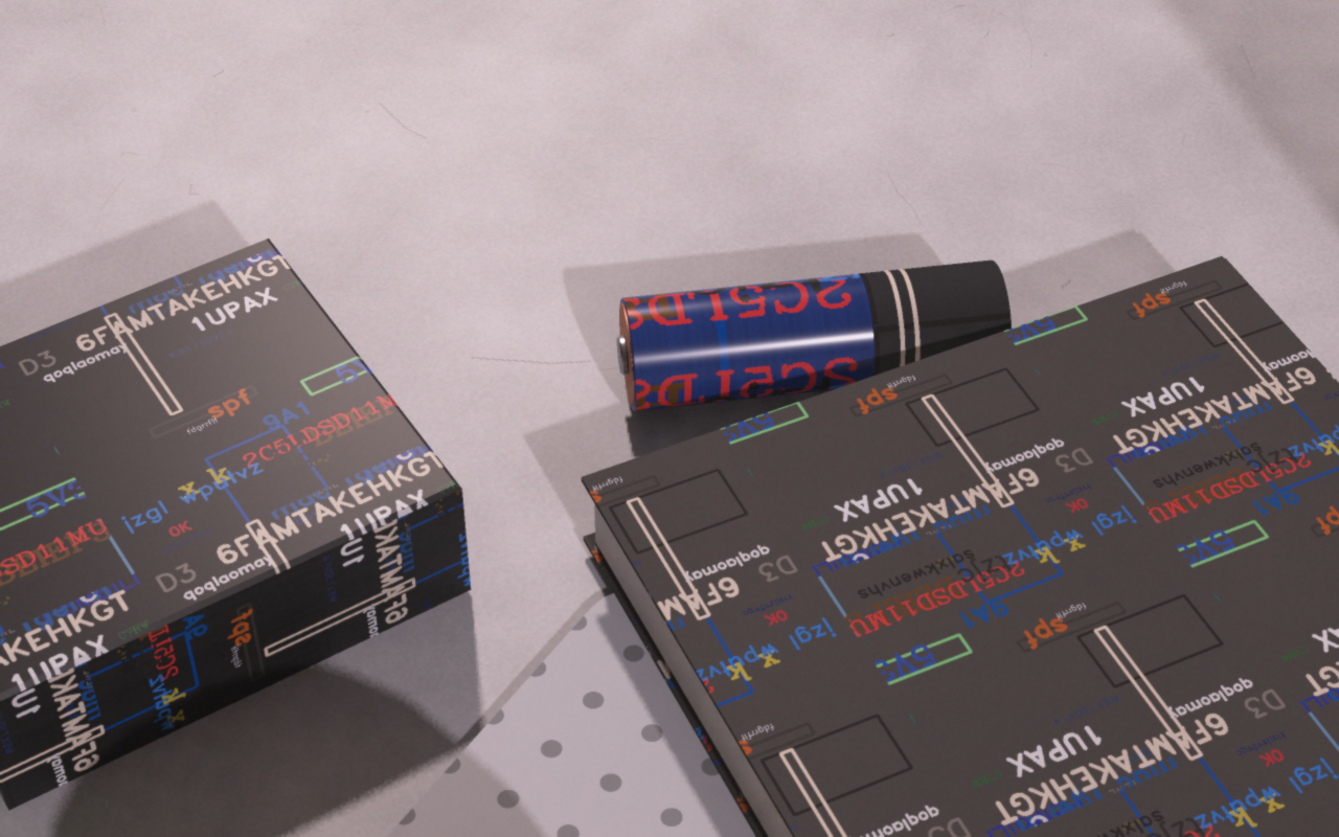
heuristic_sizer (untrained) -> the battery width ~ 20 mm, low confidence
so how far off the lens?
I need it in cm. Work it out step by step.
Actual span ≈ 2.0 cm
Endpoints: (808, 279), (820, 390)
Span in pixels = sqrt((820 - 808)^2 + (390 - 279)^2) = 112 px
Focal length ≈ 2450 px
Distance from the camera = focal length * actual span / span in pixels = 2450 * 2.0 / 112 = 43.8 cm
